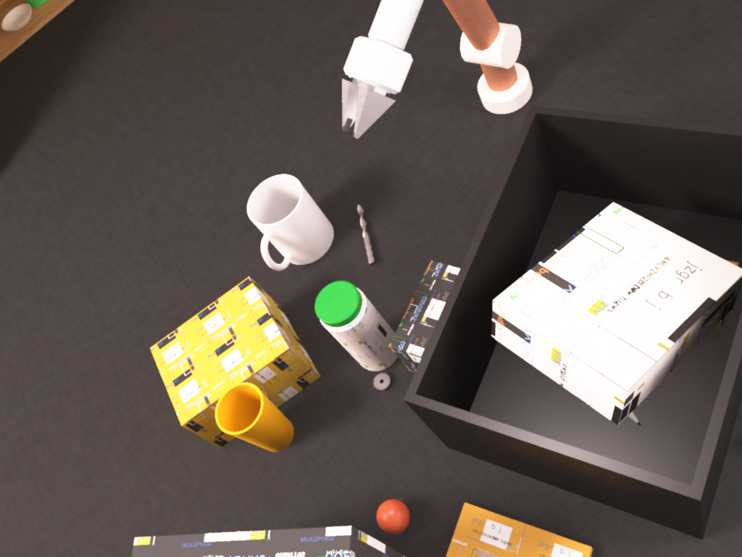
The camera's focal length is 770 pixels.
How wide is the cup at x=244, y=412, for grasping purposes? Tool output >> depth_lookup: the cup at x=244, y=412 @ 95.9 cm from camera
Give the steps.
Distance from the camera ≈ 95.9 cm (your figure)
Opposite edges: (246, 441), (265, 396)
Span in the image = √((265 - 246)² + (441 - 396)²) = 49 px
Physical span = distance from the camera × span in the image / focal length = 95.9 × 49 / 770 = 6.1 cm
